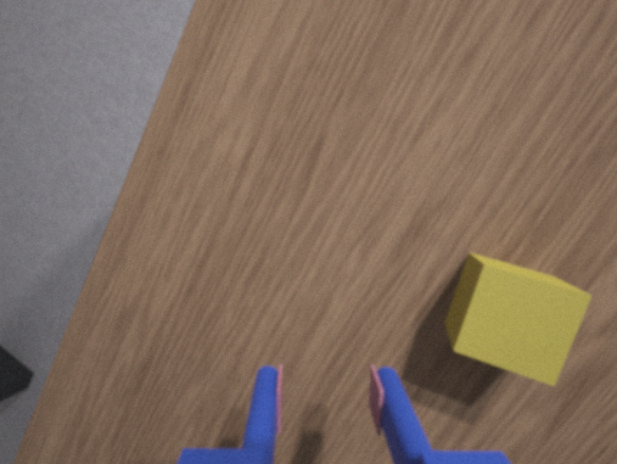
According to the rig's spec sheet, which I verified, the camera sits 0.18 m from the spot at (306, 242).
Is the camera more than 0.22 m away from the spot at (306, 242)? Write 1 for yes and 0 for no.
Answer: 0
